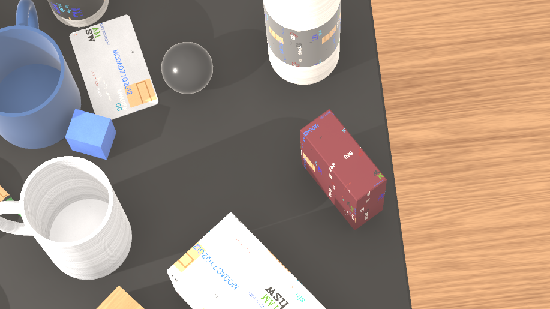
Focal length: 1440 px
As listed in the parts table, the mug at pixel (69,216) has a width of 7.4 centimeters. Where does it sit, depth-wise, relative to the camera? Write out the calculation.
Physical size ≈ 7.4 cm, as given
Edge pixels: (45, 250), (98, 167)
Size in pixels = √((98 − 45)² + (250 − 167)²) = 98 px
Depth = focal length × physical size / size in pixels = 1440 × 7.4 / 98 = 108.7 cm
